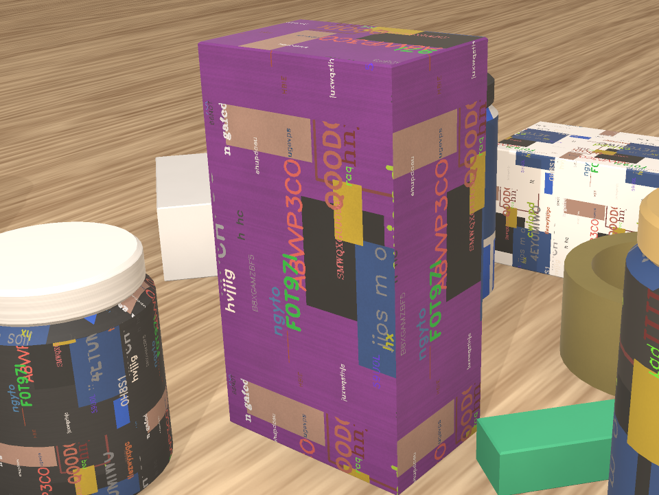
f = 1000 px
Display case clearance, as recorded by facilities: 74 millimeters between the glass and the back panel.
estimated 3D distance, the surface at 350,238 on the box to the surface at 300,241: 27 millimeters
